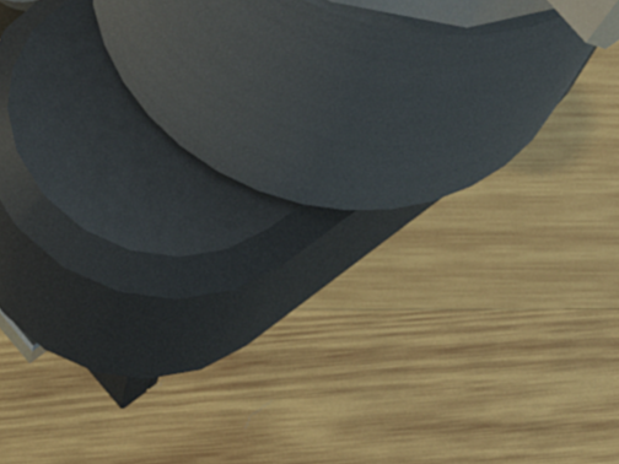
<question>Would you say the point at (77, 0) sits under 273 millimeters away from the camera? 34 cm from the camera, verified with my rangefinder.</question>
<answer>no</answer>
